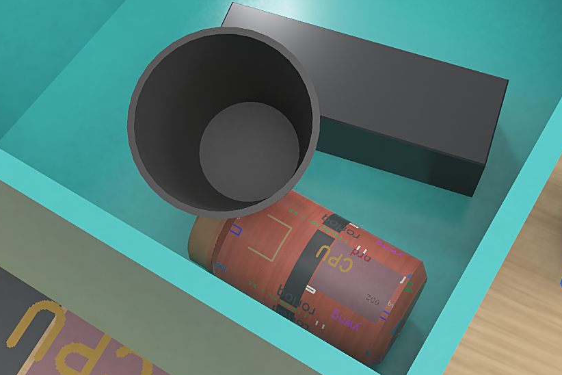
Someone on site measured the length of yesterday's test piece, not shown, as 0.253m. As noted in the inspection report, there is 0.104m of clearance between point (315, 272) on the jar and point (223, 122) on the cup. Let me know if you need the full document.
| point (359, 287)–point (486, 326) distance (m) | 0.116 |
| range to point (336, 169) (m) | 0.604 |
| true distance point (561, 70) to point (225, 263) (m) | 0.304 |
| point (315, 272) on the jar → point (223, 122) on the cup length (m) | 0.104 |
